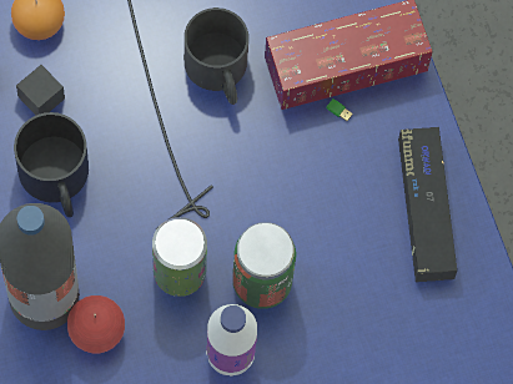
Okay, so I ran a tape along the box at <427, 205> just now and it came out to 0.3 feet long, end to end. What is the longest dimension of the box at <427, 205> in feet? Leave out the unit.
0.3
